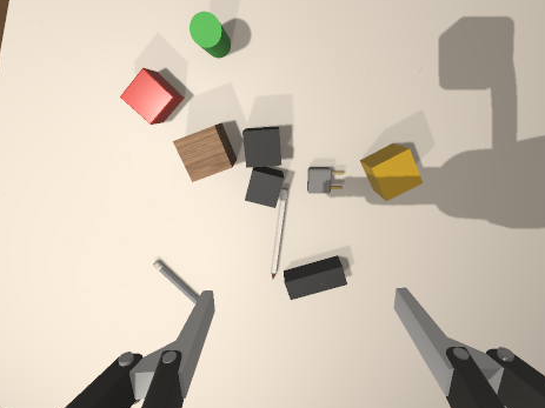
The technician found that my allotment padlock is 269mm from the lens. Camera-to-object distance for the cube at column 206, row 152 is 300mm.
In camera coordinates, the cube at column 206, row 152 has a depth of 300mm.
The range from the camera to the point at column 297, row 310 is 430mm.
